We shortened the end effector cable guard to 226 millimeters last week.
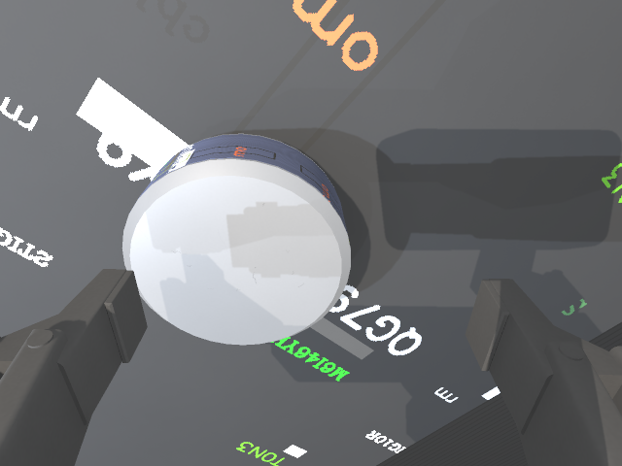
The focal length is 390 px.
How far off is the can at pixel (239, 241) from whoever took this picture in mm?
I'd say 138 mm.
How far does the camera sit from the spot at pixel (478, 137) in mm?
Around 158 mm.
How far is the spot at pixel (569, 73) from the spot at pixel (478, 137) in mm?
Around 38 mm.
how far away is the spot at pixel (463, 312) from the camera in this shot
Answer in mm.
I'd estimate 208 mm.
